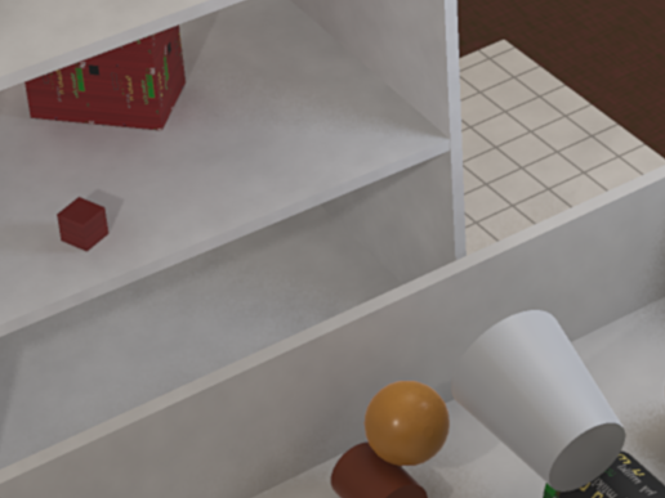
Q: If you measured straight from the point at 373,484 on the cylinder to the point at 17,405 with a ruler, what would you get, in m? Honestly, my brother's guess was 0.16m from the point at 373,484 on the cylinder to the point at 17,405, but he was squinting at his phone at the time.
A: 0.3
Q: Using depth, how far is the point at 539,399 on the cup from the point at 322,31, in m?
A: 0.4
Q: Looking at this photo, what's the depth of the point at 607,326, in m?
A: 2
